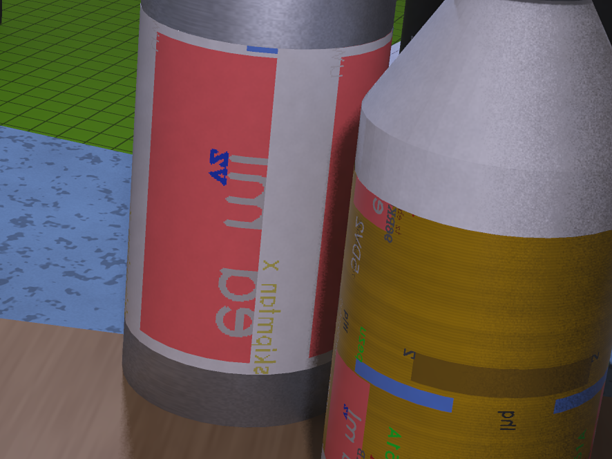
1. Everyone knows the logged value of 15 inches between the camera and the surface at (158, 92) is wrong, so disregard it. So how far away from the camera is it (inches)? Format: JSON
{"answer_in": 13.9}
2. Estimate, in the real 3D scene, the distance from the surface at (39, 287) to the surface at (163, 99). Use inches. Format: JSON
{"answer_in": 4.2}
